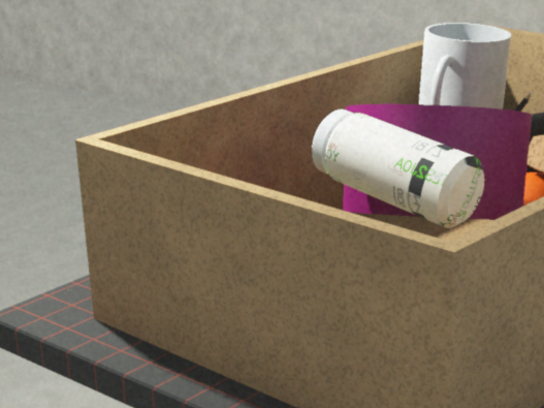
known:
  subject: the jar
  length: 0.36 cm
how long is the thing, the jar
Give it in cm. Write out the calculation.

0.36 cm can't be right, so I'll go by the picture.
Depth ≈ 99.5 cm
Opposite edges: (316, 134), (479, 199)
Apparent span = √((479 − 316)² + (199 − 134)²) = 175 px
Focal length ≈ 1210 px
Real span = depth × apparent span / focal length = 99.5 × 175 / 1210 = 14.4 cm
